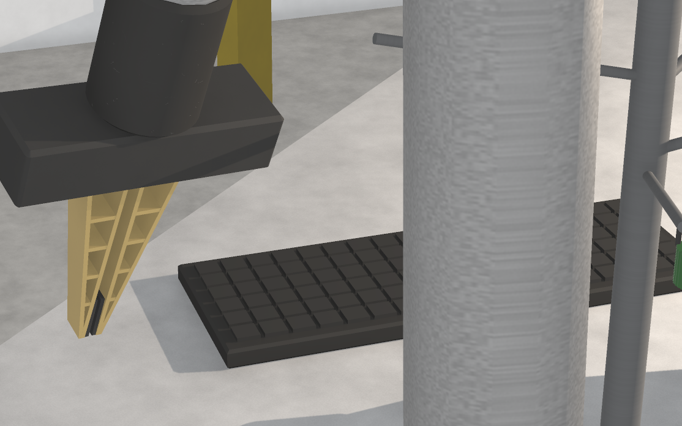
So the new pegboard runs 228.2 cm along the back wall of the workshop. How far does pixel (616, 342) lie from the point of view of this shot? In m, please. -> Approx. 0.872 m.
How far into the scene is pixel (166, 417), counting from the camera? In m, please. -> Approx. 1.014 m.
